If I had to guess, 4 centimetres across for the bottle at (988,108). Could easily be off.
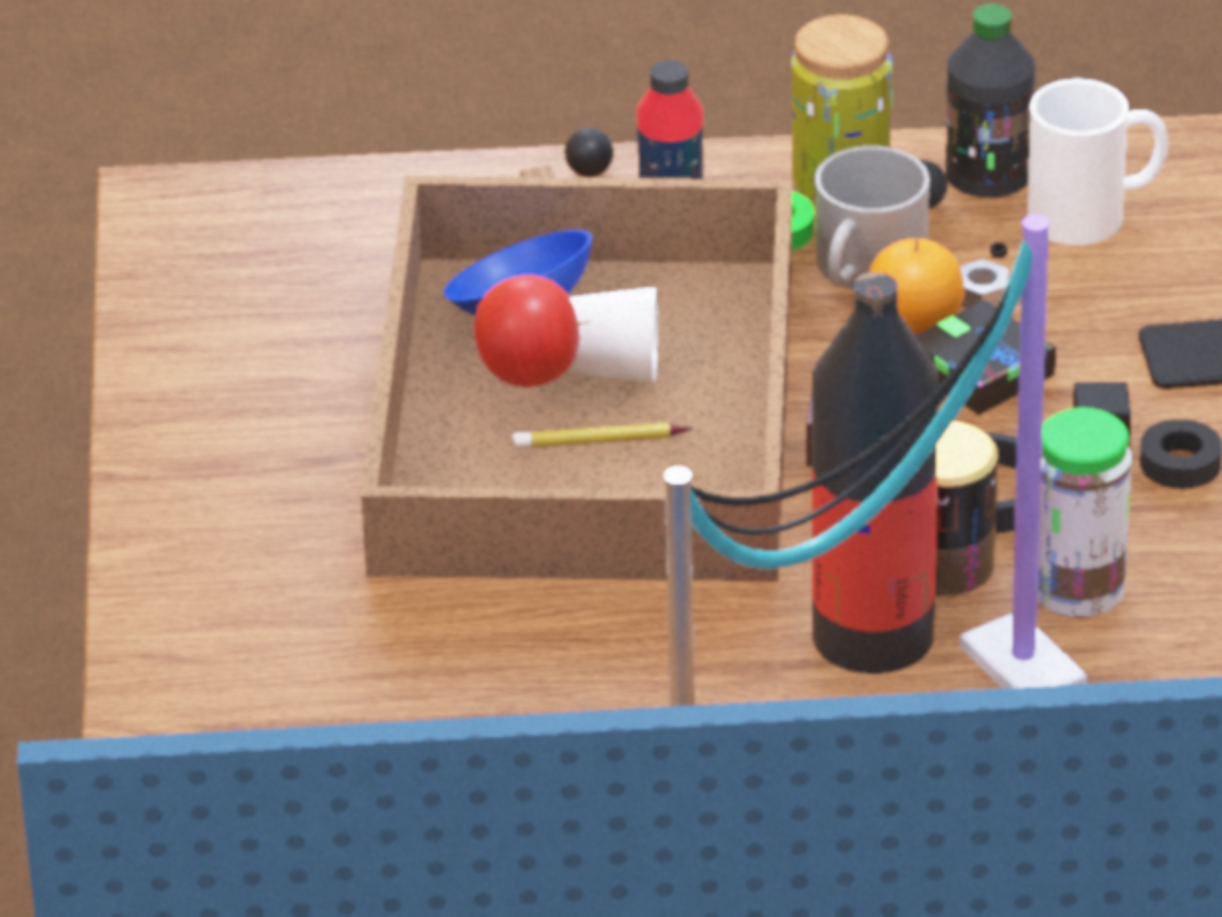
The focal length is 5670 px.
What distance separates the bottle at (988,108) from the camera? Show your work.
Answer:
Real span: about 6.5 cm
Endpoints: (948, 99), (1031, 102)
Apparent span = sqrt((1031 - 948)^2 + (102 - 99)^2) = 83 px
Depth = focal length * real span / apparent span = 5670 * 6.5 / 83 = 444.0 cm
